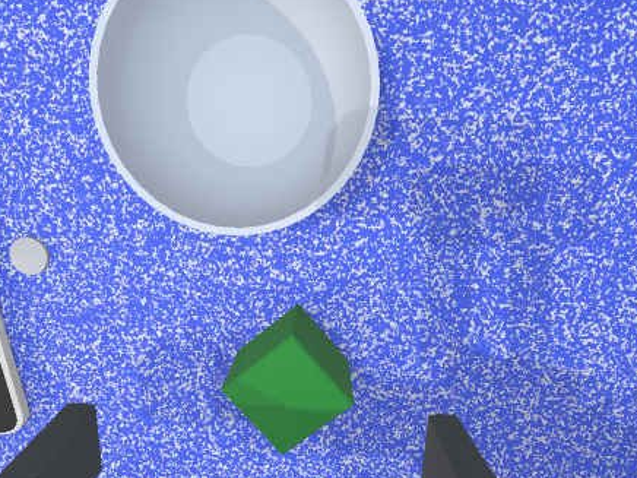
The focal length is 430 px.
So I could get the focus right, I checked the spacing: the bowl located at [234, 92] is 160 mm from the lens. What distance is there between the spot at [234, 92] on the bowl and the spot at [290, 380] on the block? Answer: Approx. 106 mm.
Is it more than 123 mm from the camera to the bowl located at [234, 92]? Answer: Yes.
